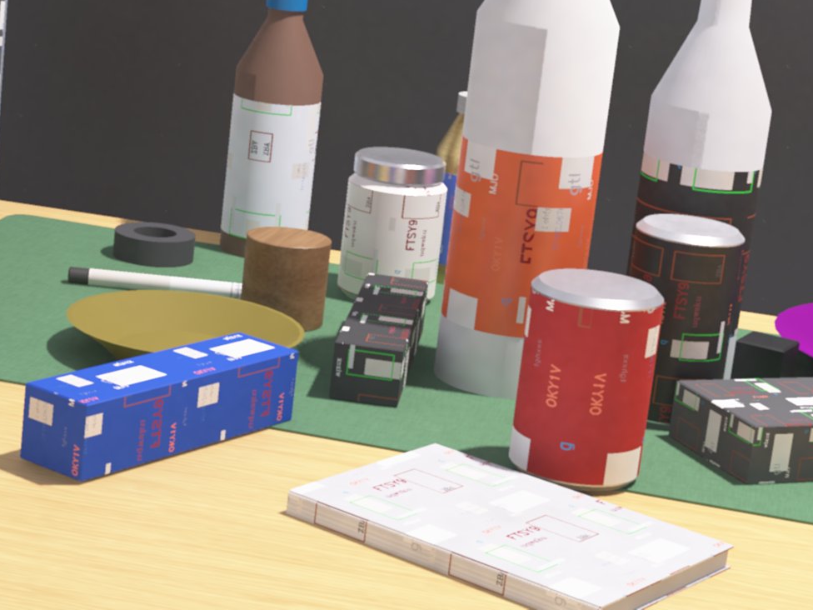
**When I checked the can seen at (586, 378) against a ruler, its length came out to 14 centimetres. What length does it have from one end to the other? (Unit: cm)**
14 centimetres

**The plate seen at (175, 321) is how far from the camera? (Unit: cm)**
165.5 centimetres

